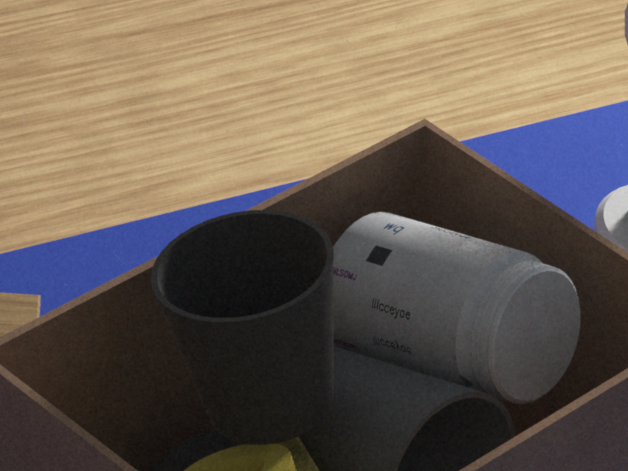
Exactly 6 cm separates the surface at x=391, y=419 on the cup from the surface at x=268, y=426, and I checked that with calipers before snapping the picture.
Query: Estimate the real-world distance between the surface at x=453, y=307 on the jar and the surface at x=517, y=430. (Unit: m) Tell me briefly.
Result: Straight line: 0.17 m.
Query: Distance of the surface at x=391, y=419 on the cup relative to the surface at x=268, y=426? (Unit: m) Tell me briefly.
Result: It comes to 0.06 m.
